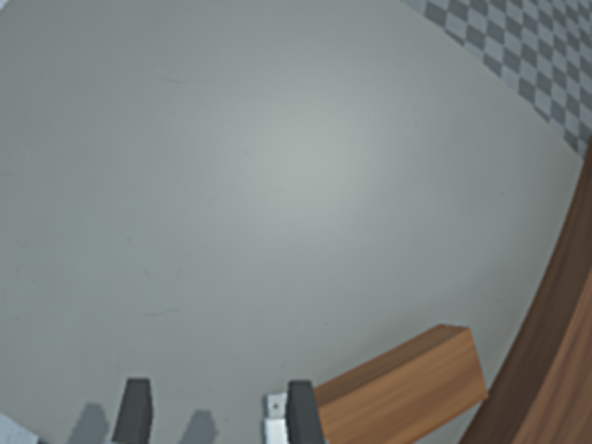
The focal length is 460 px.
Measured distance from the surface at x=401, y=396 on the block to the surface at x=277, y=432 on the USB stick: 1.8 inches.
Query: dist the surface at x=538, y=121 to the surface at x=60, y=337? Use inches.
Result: 9.4 inches
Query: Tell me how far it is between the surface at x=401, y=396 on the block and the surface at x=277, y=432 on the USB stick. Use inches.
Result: 1.8 inches
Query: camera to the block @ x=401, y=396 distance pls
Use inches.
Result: 5.9 inches
